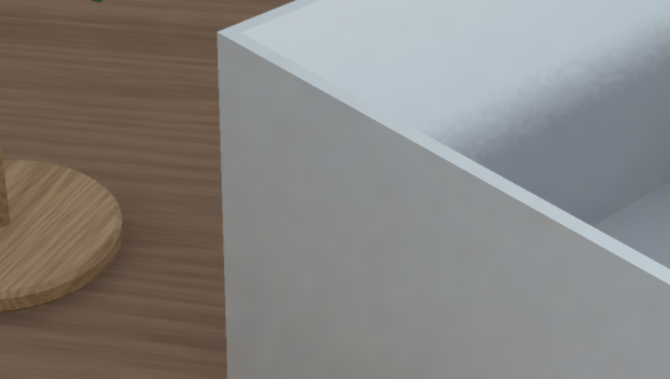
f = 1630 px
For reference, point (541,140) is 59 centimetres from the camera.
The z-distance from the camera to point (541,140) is 59 centimetres.
